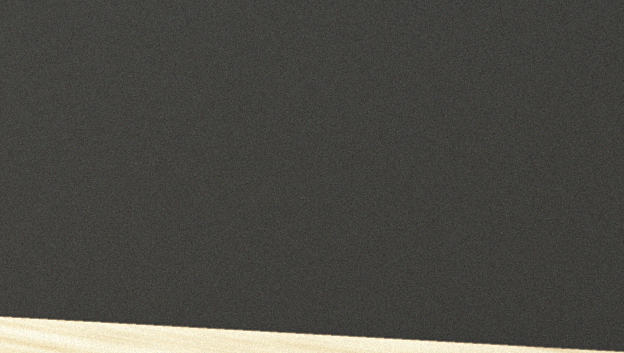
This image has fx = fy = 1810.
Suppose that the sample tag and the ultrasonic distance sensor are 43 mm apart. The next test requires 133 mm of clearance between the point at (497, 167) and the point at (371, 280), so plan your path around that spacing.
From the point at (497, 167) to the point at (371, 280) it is 78 mm.
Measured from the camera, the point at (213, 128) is 765 mm away.
